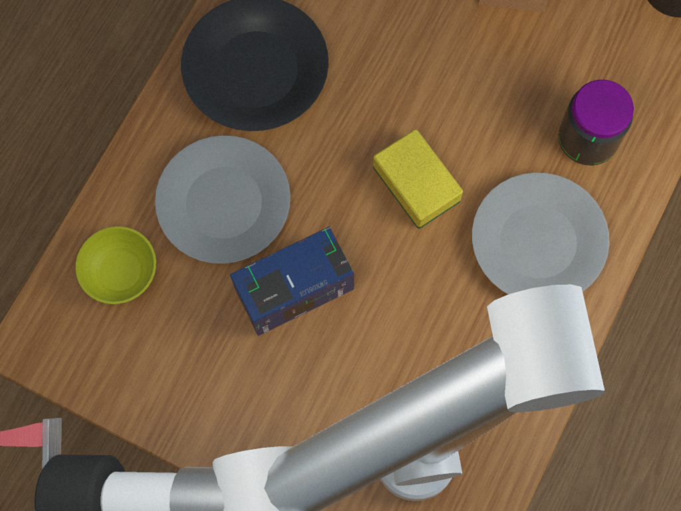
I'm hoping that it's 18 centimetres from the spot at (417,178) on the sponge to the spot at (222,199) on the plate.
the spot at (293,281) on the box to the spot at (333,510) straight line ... 27.5 centimetres
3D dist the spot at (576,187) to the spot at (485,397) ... 69 centimetres
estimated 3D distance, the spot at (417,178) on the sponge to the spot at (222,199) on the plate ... 24.9 centimetres
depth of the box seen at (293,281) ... 143.2 centimetres
